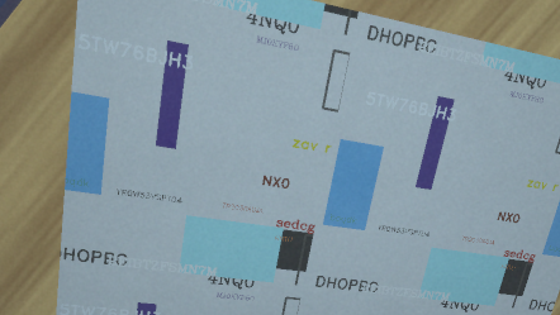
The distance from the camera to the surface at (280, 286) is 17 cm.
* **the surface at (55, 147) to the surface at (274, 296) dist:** 10 cm.
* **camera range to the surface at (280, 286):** 17 cm.
